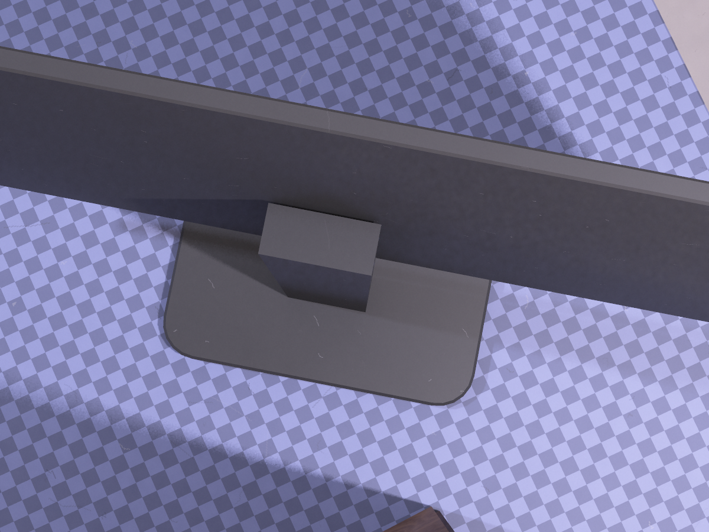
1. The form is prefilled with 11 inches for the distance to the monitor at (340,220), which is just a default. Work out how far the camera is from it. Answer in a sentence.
Its depth is about 23 inches.
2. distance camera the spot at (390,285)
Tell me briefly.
Depth: 33.5 inches.
